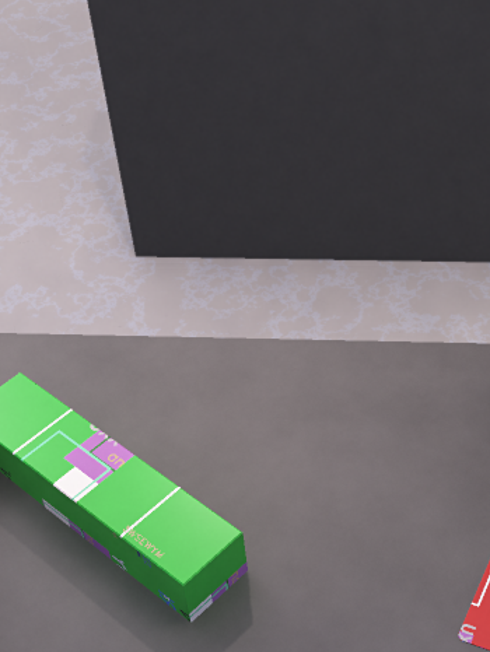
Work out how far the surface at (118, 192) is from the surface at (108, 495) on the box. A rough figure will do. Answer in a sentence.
The distance from the surface at (108, 495) on the box to the surface at (118, 192) is 179 cm.
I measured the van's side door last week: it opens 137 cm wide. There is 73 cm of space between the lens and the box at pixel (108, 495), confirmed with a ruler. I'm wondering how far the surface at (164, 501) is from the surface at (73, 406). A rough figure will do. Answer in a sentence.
Taking depth into account, the surface at (73, 406) and the surface at (164, 501) are 15 cm apart.
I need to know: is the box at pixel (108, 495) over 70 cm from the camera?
Yes
